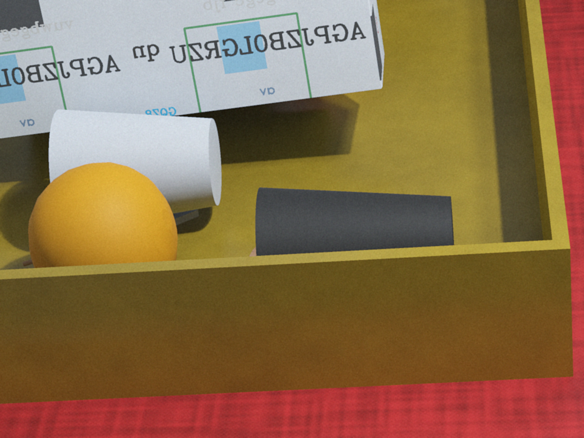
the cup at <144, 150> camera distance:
39.6 inches.
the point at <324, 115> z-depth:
44.4 inches.
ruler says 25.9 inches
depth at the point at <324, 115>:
25.9 inches.
